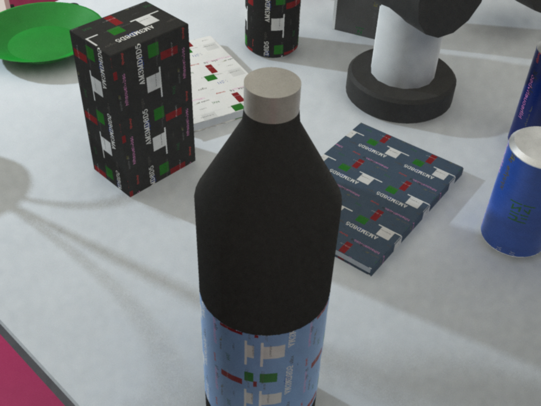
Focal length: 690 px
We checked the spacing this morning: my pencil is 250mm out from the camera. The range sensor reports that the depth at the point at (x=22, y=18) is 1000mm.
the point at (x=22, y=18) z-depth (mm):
1000
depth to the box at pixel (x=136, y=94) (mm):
670
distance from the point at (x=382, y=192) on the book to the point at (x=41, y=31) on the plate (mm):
566
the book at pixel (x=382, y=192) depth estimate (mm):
741
